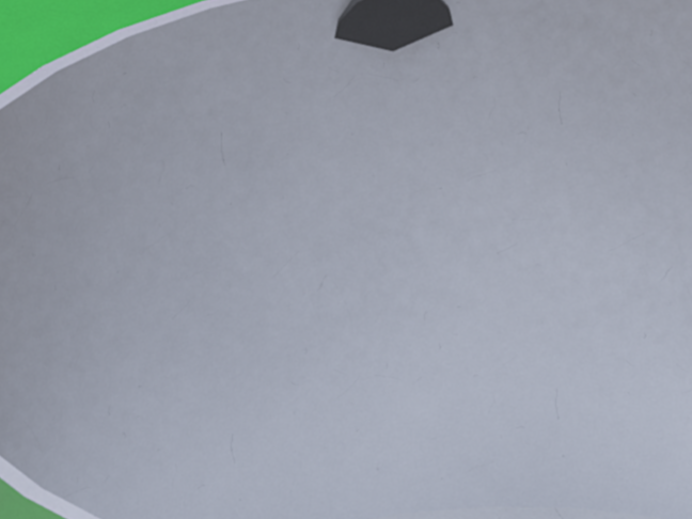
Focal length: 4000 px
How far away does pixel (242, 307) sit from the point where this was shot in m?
Depth: 0.714 m.

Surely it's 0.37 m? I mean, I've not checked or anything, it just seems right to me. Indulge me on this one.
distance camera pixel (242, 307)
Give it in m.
Roughly 0.714 m from the viewpoint.

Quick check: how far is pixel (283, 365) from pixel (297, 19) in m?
Roughly 0.068 m.

